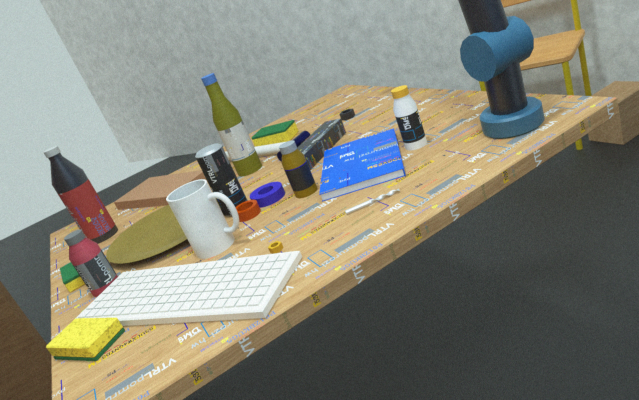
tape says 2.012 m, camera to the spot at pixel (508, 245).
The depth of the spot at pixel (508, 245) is 2.012 m.
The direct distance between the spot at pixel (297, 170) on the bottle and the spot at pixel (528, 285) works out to 1.18 m.
